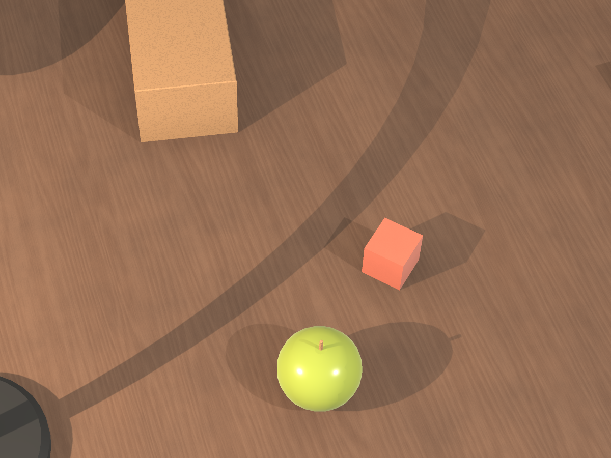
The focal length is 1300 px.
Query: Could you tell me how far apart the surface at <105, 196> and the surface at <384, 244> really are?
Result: Approx. 228mm.
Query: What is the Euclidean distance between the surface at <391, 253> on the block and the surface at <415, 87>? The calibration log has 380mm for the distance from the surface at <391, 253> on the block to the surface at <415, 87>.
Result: 380mm.
